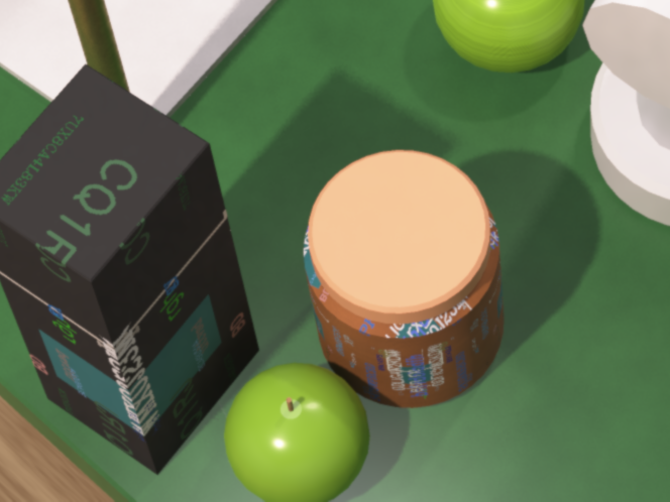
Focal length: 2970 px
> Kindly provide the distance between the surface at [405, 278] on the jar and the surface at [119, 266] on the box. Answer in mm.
around 147 millimetres
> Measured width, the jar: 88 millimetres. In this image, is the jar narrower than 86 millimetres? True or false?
false
